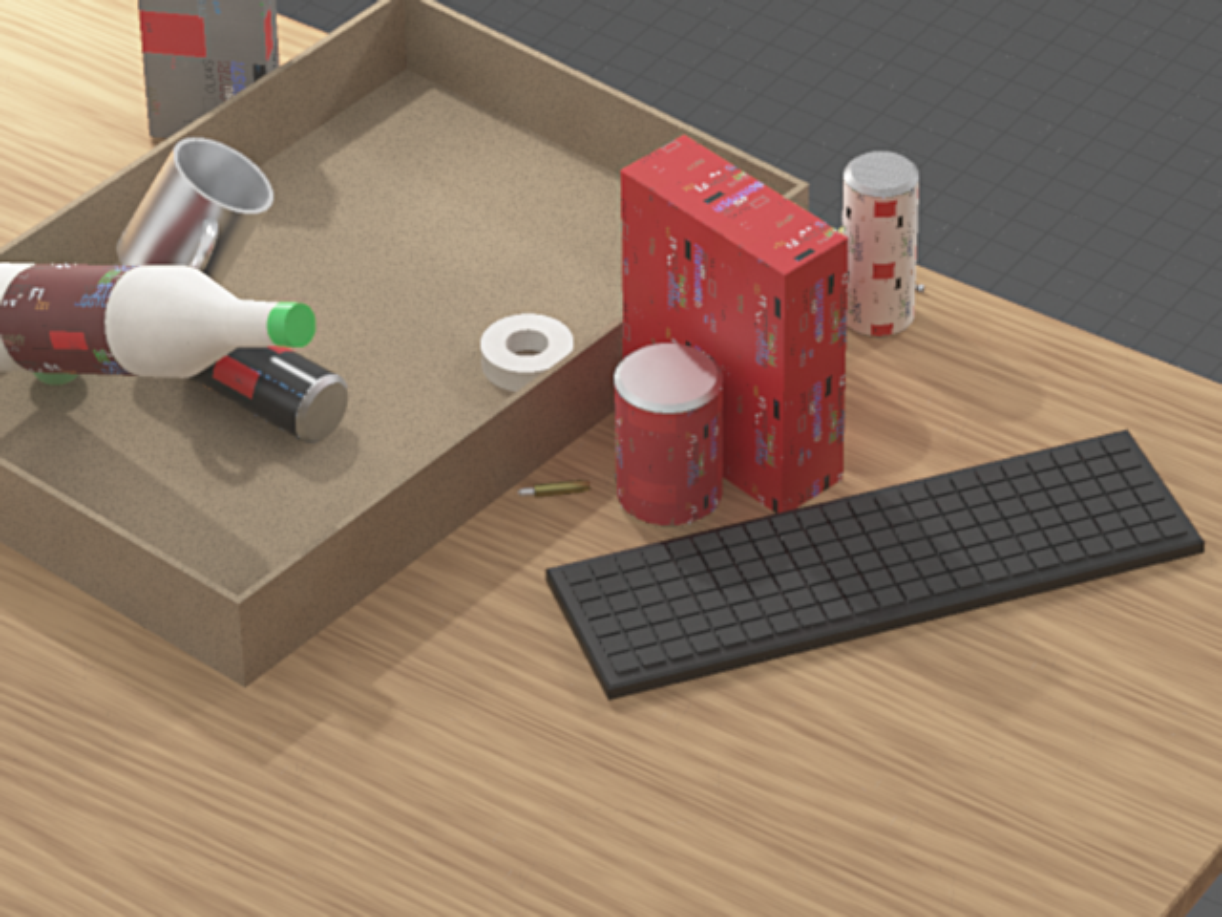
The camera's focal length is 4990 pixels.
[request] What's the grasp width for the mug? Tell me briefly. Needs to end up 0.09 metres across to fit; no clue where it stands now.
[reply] 0.08 metres wide.
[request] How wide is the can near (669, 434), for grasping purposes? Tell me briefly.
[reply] Looks like 0.07 metres.
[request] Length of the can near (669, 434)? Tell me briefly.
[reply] close to 0.13 metres
